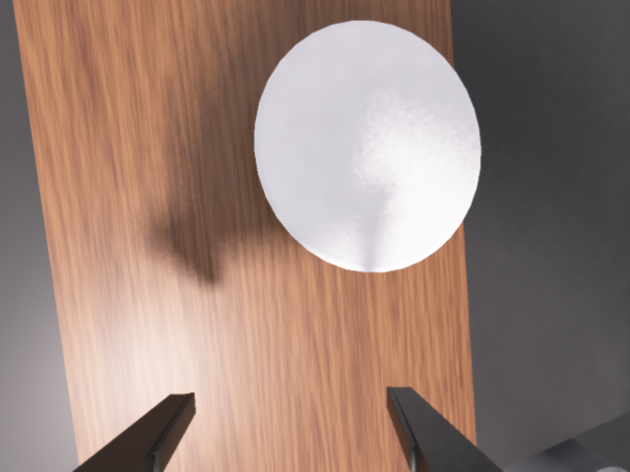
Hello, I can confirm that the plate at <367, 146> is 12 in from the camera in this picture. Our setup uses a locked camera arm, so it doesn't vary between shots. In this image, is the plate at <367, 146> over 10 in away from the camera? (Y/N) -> Y.
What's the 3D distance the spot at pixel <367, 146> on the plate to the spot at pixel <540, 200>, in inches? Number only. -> 8
